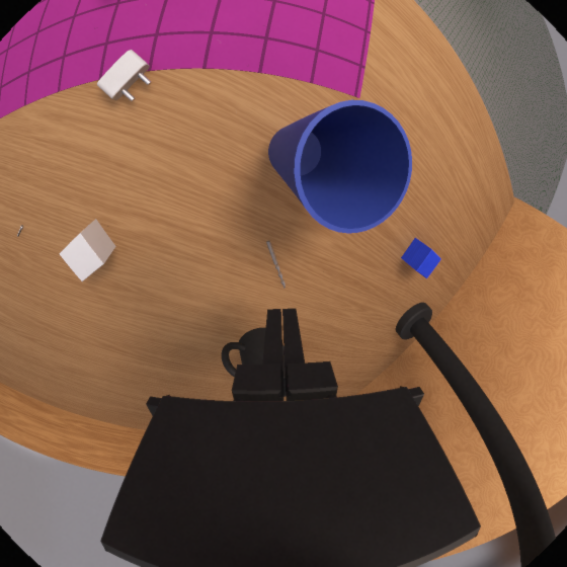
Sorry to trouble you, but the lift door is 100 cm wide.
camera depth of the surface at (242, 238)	24 cm
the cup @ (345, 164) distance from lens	17 cm
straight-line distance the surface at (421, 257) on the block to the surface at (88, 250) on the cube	39 cm
